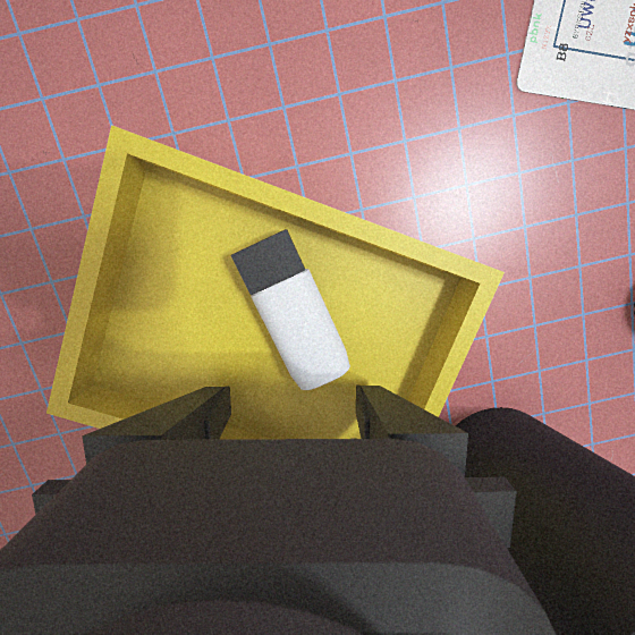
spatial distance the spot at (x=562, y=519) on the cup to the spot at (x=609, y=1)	16 centimetres
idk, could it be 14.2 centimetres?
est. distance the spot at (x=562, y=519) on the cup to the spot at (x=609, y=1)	16 centimetres
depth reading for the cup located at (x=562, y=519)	9.2 centimetres
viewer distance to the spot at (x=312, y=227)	13.5 centimetres
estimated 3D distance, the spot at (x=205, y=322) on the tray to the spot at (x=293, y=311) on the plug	3.7 centimetres
